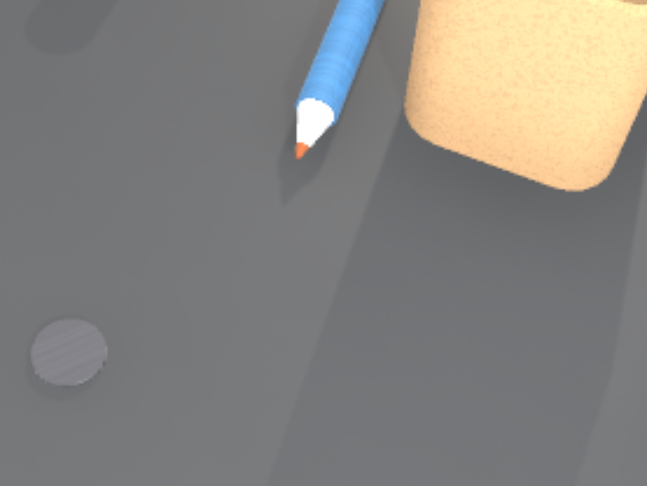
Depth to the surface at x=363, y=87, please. 37.4 cm.
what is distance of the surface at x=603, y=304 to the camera 33.7 cm.
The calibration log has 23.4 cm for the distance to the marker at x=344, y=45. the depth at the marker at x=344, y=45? 23.4 cm.
